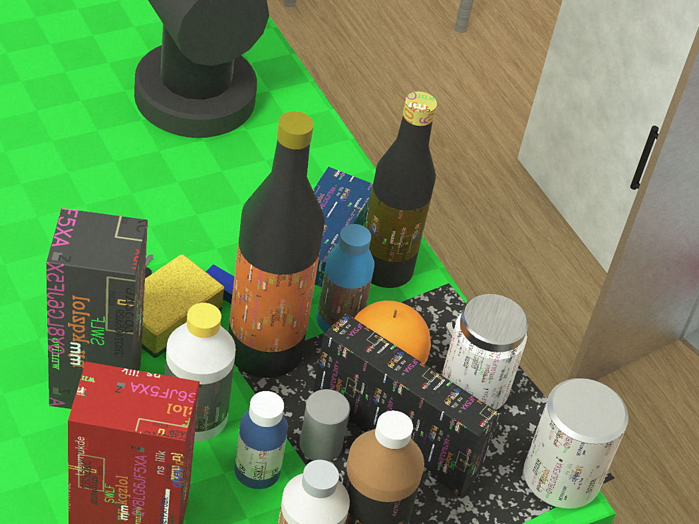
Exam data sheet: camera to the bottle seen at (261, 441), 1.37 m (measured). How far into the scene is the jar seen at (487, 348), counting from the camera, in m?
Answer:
1.44
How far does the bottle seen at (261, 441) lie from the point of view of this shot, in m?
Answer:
1.37
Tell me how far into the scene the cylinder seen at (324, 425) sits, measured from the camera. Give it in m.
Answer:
1.41
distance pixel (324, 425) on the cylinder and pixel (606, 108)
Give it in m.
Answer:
1.54
